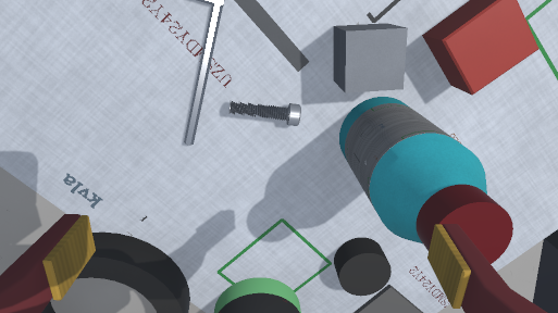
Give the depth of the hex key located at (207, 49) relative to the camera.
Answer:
201 millimeters
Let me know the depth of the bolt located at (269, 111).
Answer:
212 millimeters
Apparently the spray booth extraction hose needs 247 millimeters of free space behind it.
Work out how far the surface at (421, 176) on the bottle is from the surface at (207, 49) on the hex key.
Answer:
124 millimeters
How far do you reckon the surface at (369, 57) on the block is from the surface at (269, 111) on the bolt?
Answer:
61 millimeters
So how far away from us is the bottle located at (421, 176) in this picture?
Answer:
149 millimeters
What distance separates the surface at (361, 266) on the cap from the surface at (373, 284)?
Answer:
18 millimeters
